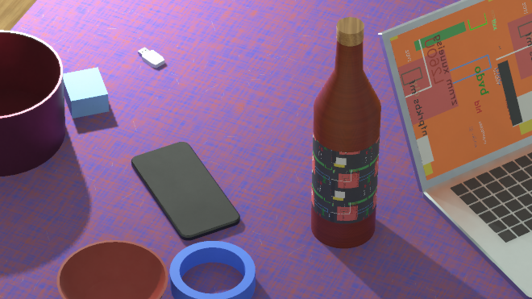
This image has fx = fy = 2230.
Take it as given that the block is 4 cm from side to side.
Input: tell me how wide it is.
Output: 4 cm.
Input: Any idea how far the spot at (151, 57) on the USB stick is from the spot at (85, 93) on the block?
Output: 10 cm.
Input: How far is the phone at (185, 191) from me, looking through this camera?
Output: 203 cm.
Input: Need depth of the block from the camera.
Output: 211 cm.
